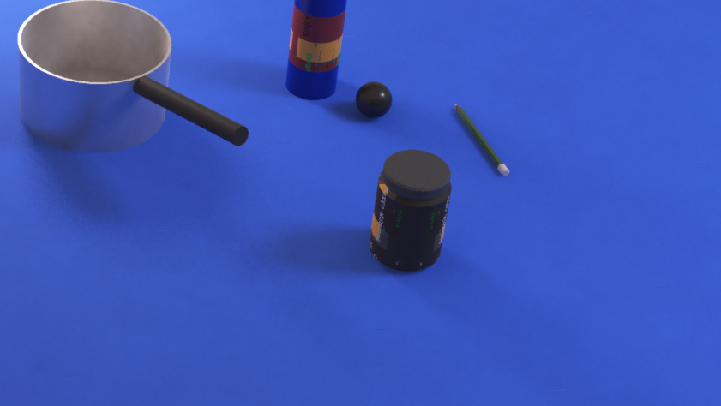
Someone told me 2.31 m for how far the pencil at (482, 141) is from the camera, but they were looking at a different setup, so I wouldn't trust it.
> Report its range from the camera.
2.28 m.
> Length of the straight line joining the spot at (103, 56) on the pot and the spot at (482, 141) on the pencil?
It comes to 0.45 m.
